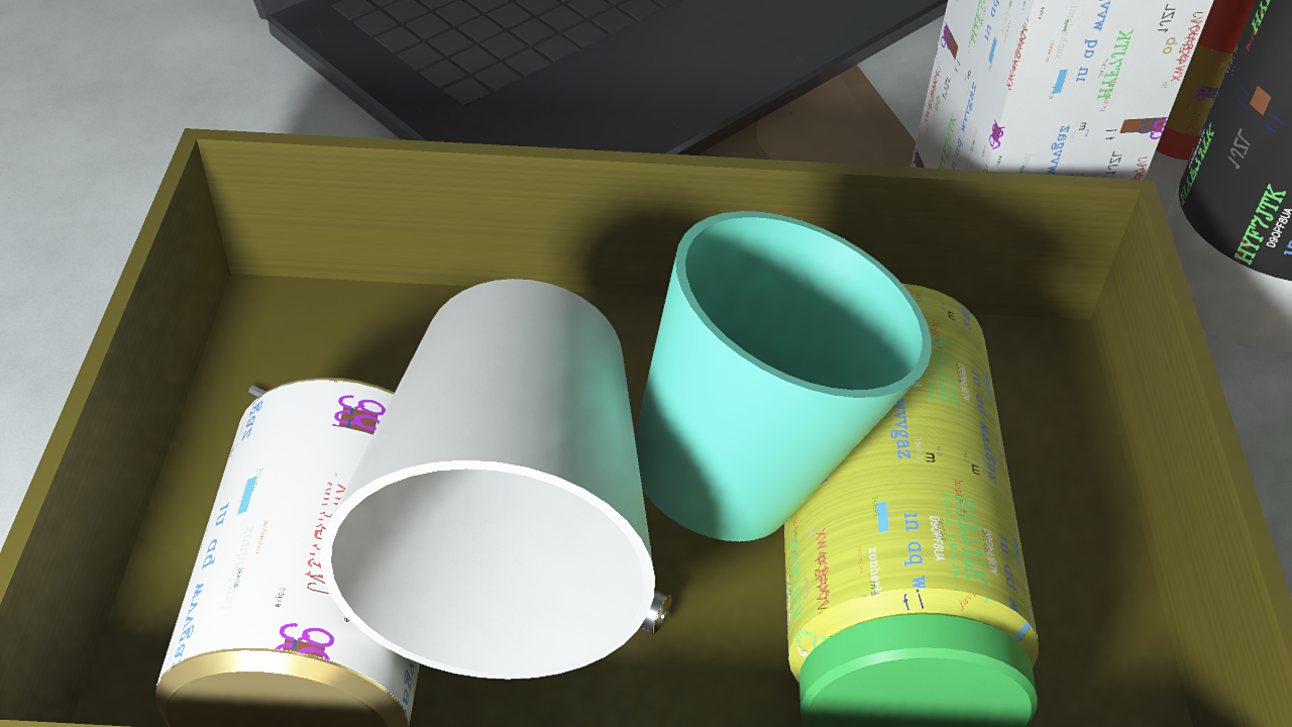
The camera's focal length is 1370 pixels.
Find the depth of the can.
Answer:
39.4 centimeters
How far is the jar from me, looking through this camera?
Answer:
40.6 centimeters
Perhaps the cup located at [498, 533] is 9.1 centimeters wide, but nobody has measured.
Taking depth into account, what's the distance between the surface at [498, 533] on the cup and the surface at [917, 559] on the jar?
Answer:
13.1 centimeters
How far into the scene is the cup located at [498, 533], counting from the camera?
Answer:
43.6 centimeters
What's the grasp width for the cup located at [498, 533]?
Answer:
8.4 centimeters
